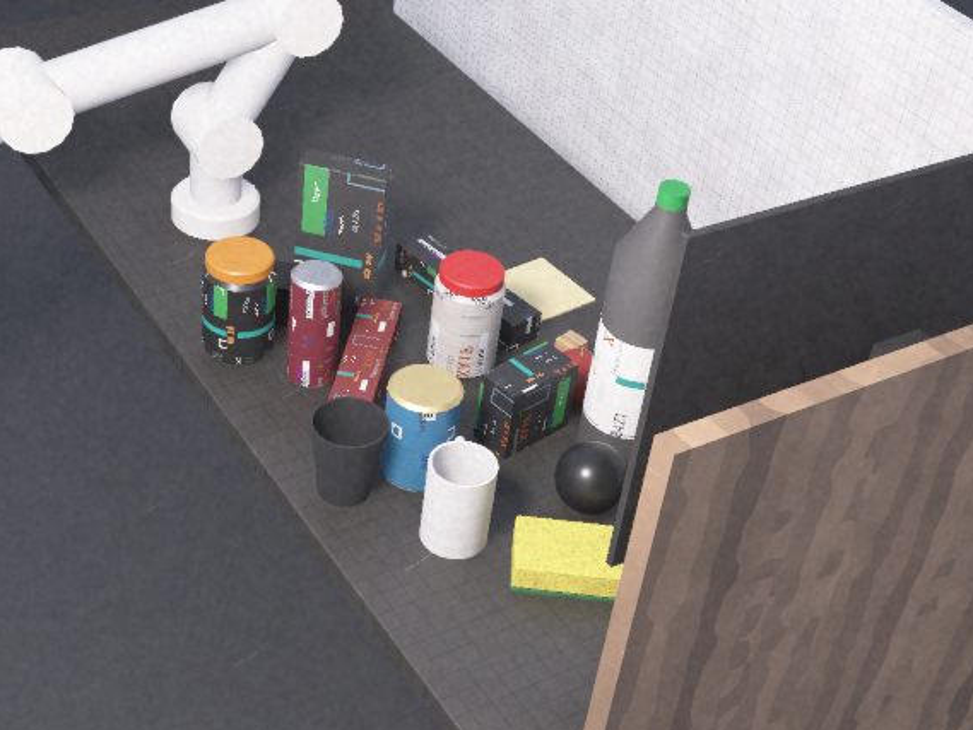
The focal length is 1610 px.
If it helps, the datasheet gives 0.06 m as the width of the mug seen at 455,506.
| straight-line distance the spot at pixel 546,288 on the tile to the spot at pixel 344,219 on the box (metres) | 0.26 |
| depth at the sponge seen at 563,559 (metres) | 1.41 |
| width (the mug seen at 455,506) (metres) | 0.06 |
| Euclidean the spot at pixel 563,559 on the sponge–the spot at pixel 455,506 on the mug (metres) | 0.11 |
